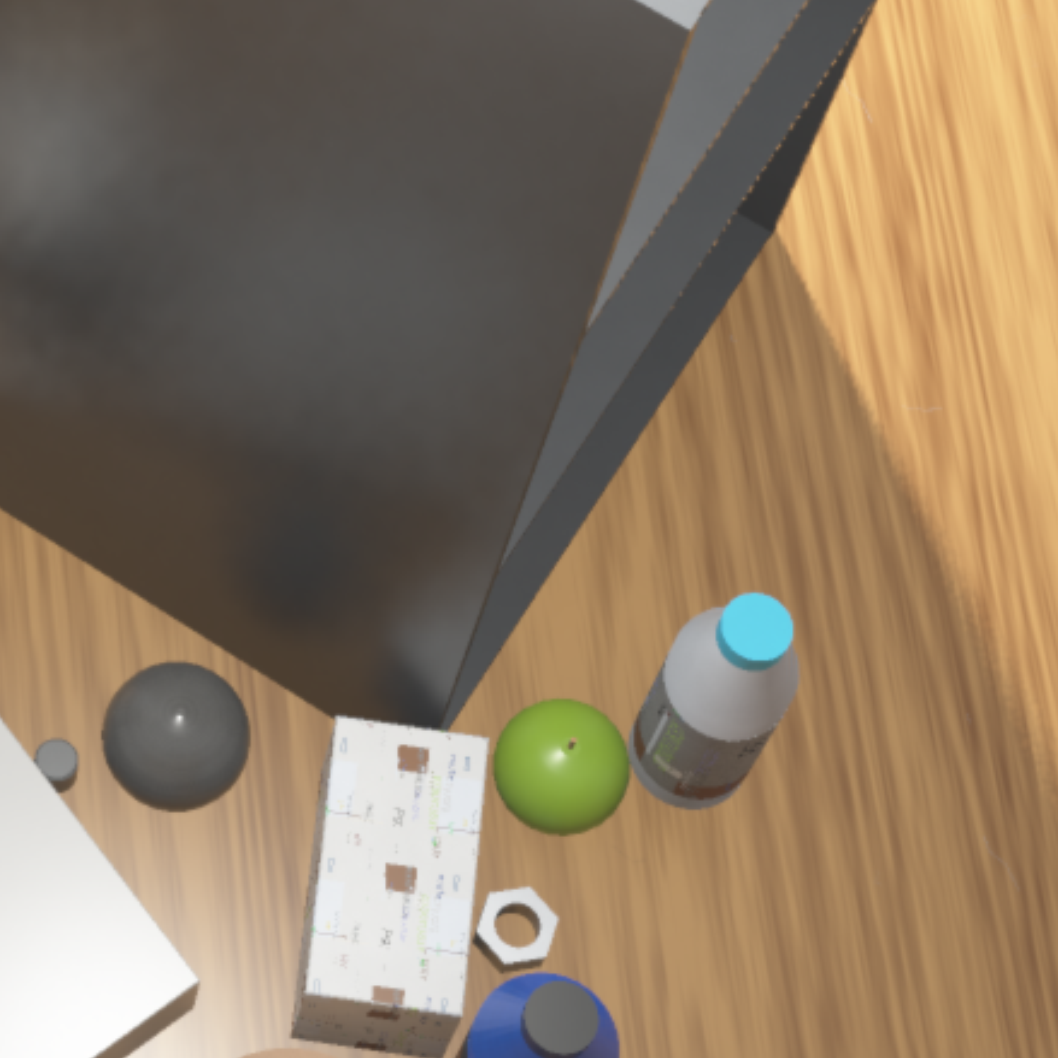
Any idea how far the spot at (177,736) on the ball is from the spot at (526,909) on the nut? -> approx. 0.18 meters
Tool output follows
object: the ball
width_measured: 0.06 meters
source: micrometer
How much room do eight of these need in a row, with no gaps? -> 0.48 meters
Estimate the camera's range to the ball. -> approx. 1.58 meters
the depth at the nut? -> approx. 1.6 meters
